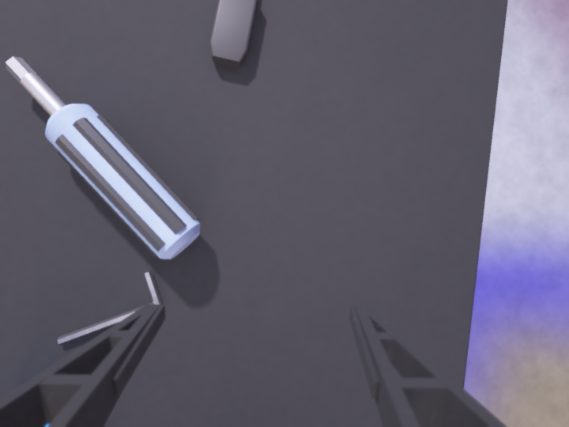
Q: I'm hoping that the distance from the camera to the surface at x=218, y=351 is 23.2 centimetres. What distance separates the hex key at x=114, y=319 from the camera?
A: 16.7 centimetres.
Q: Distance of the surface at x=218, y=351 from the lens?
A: 17.4 centimetres.
